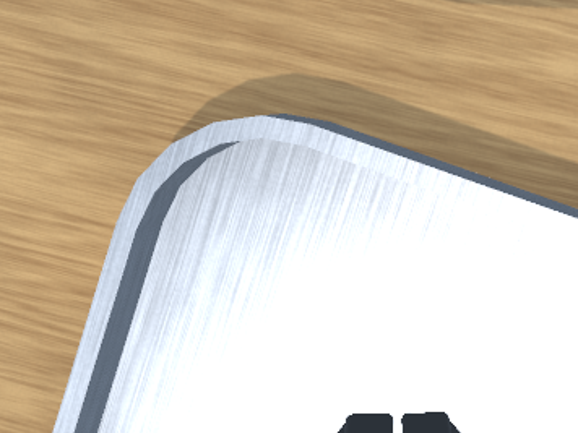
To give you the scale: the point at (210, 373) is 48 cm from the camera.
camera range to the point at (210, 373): 48 cm
